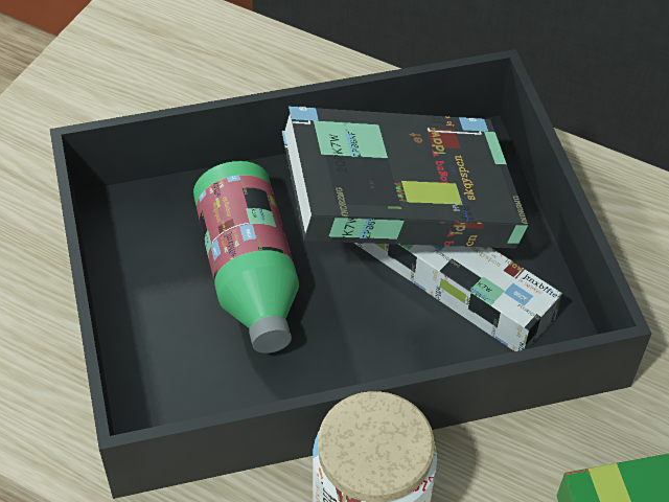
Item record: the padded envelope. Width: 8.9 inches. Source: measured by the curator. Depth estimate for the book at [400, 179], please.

~37.7 inches

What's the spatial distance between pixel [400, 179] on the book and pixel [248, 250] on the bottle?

~5.1 inches

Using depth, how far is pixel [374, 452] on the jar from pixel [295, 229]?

~11.5 inches

